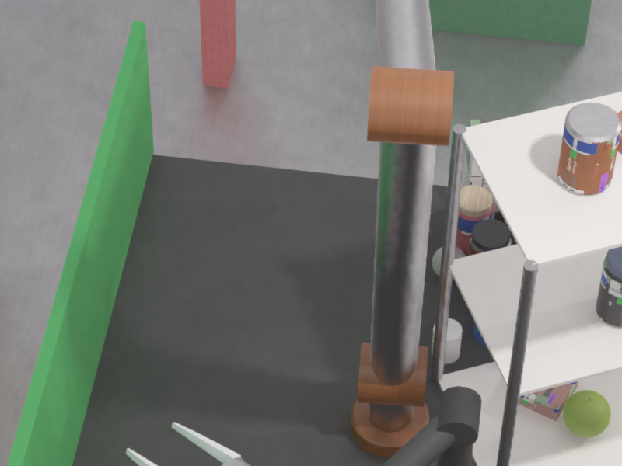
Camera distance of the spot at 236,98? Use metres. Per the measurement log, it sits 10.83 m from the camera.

10.83 m.

